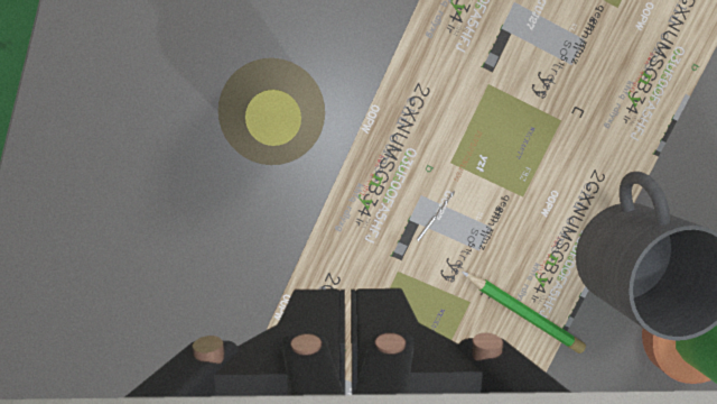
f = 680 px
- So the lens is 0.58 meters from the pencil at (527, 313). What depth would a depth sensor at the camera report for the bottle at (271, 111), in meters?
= 0.37
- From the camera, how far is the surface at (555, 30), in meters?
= 0.55
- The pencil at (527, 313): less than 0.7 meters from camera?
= Yep.
